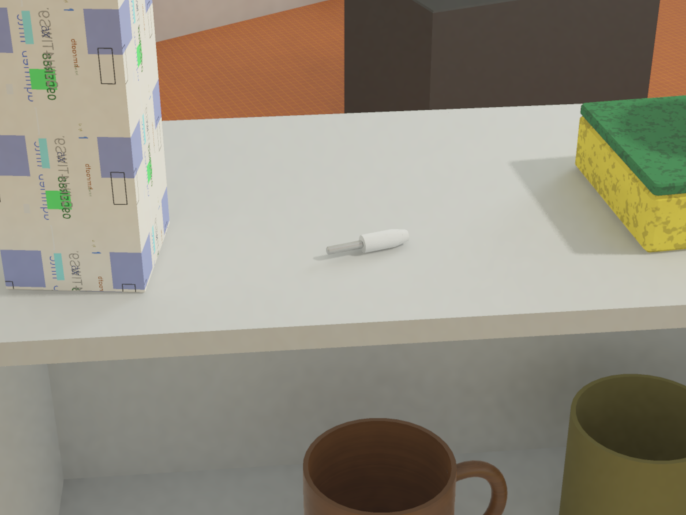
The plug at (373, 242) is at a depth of 590 mm.
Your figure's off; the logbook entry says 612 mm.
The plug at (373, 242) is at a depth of 612 mm.
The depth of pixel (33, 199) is 561 mm.
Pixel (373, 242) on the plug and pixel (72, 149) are 153 mm apart.
